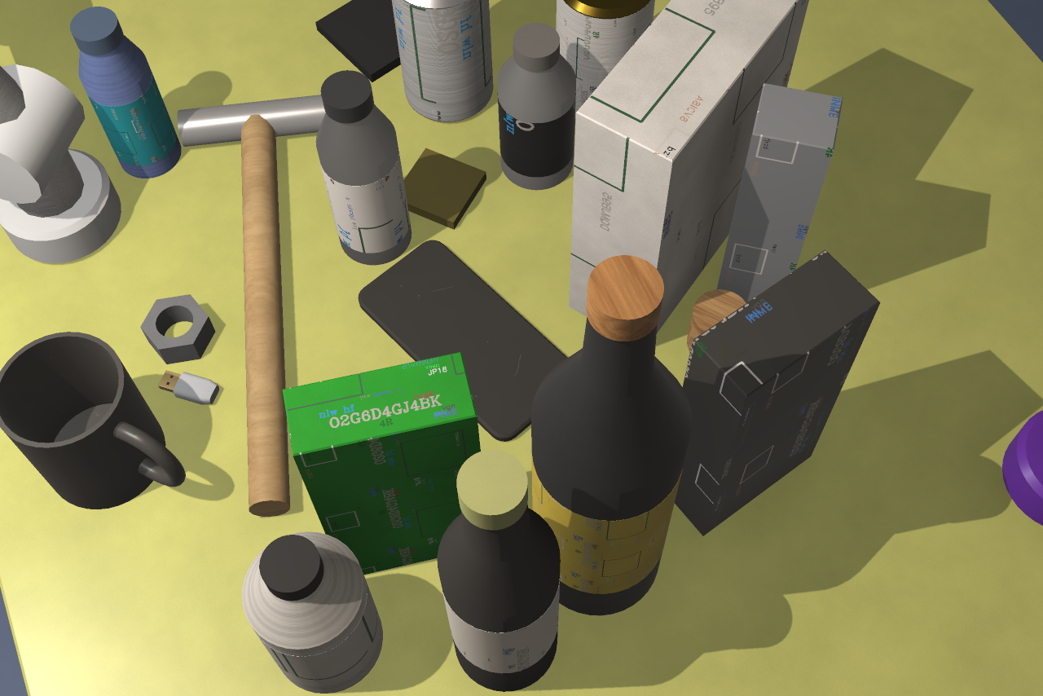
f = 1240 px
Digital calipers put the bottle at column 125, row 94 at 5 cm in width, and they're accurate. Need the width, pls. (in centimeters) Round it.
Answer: 5 cm
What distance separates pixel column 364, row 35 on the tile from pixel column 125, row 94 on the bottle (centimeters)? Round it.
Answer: 24 cm
